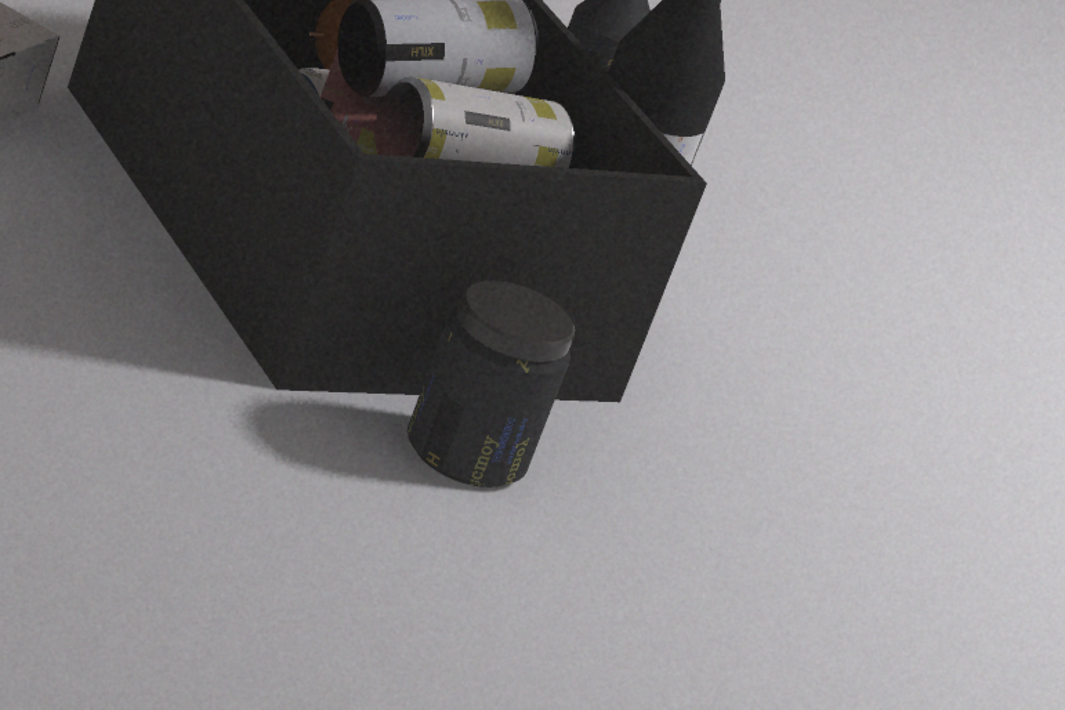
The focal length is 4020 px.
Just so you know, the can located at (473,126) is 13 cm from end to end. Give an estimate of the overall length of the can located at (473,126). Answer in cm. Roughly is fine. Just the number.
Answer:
13
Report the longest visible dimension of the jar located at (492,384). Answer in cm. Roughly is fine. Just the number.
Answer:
12
